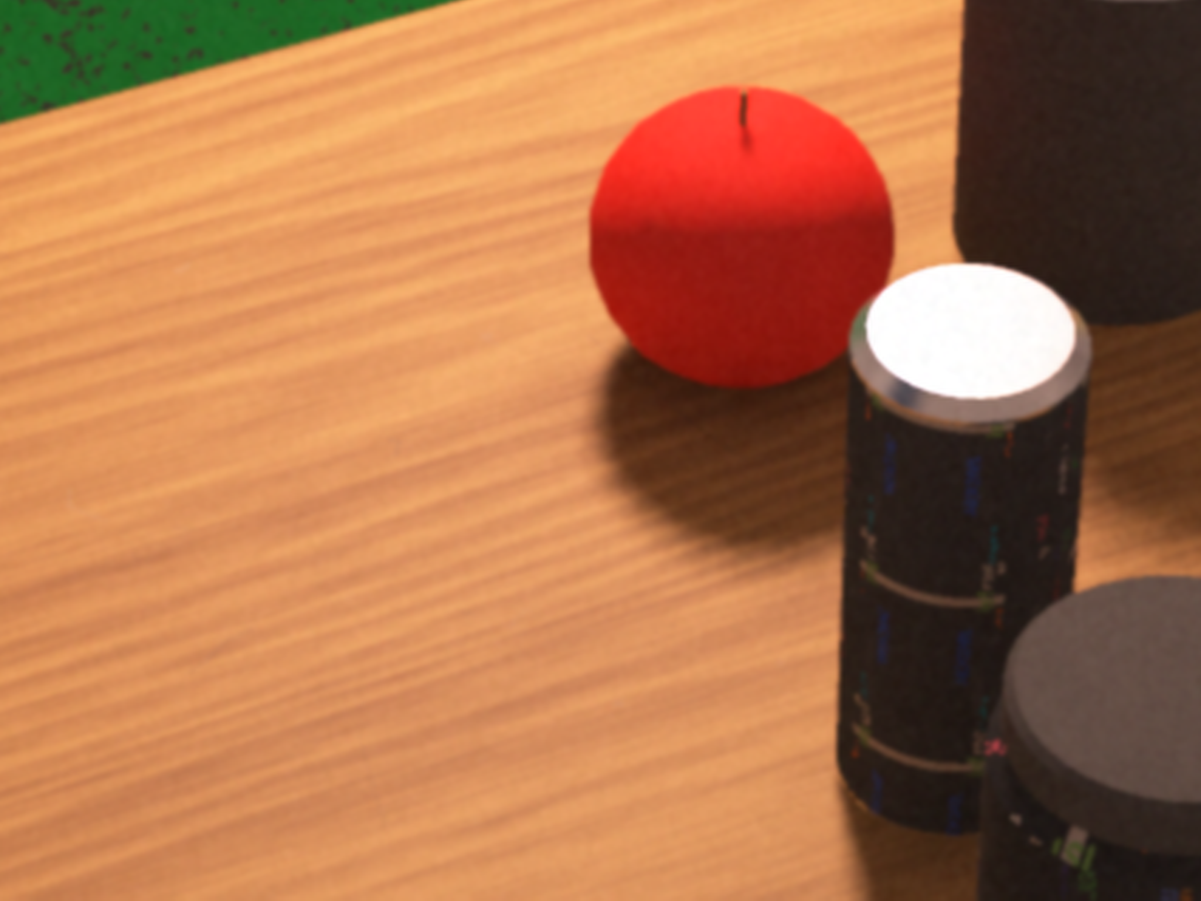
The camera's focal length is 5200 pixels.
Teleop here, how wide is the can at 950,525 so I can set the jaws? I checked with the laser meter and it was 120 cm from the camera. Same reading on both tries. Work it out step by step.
Depth ≈ 120.0 cm (given)
Edges: (842, 548), (1074, 556)
Size in the image = √((1074 - 842)² + (556 - 548)²) = 232 px
Physical size = depth · size in the image / focal length = 120.0 · 232 / 5200 = 5.4 cm
